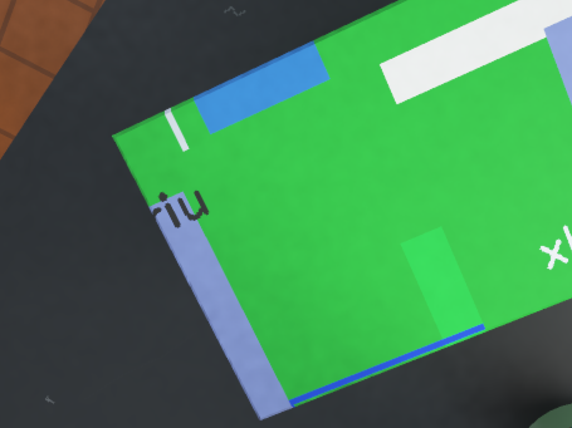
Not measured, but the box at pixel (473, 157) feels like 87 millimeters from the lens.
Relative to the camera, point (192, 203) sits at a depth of 133 millimeters.
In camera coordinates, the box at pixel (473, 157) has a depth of 121 millimeters.
